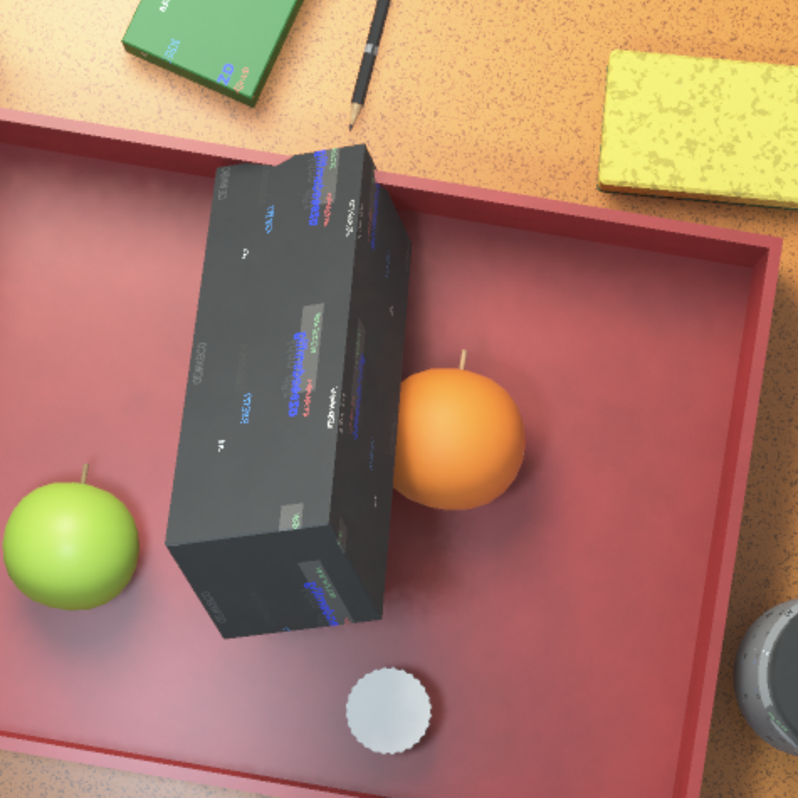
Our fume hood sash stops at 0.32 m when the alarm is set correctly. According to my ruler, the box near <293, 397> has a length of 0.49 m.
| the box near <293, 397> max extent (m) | 0.49 |
